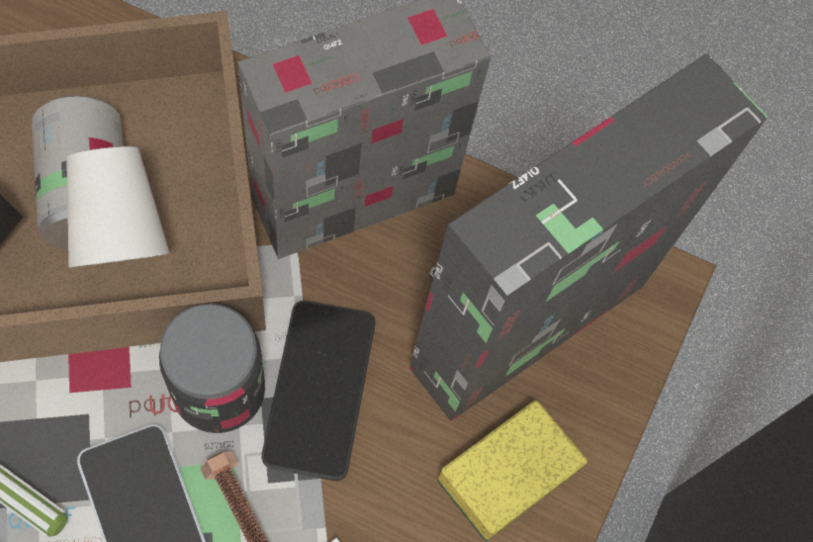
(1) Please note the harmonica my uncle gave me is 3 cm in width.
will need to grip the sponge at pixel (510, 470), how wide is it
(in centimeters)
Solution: 6.3 centimeters
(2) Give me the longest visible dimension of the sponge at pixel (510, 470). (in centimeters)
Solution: 10 centimeters
